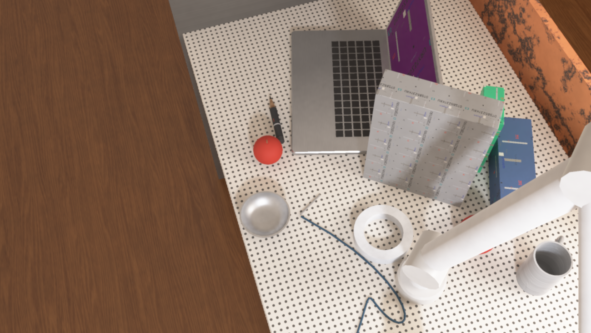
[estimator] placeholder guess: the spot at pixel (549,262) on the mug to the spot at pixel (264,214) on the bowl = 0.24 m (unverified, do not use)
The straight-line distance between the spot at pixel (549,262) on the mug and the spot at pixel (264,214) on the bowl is 0.543 m.
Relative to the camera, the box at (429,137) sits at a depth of 1.036 m.
